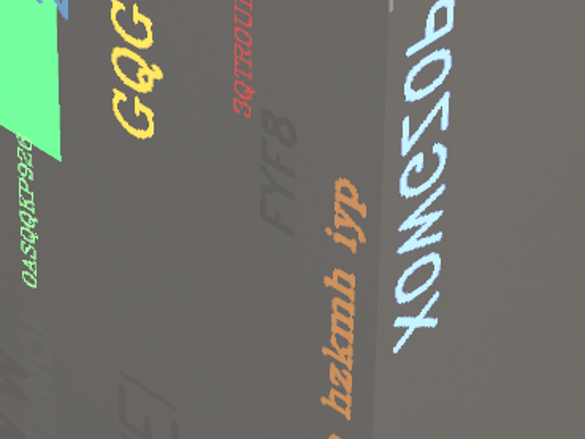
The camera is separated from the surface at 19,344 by 25 cm.
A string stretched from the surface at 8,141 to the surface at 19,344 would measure 2 cm.
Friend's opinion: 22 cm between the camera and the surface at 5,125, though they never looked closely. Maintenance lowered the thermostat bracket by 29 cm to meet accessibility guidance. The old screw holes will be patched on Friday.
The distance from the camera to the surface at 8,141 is 24 cm.
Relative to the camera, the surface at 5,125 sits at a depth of 24 cm.
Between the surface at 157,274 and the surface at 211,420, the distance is 1 cm.
